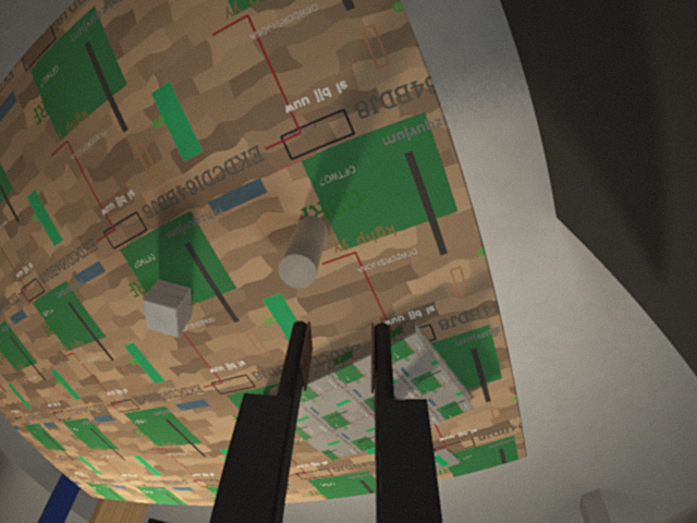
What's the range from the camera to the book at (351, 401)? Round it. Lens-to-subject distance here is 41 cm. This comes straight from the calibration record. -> That's 41 cm.
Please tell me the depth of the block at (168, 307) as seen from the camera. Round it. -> That's 34 cm.
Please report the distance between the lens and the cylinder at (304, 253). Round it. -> It's 27 cm away.
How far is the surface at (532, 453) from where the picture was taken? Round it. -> The depth is 166 cm.
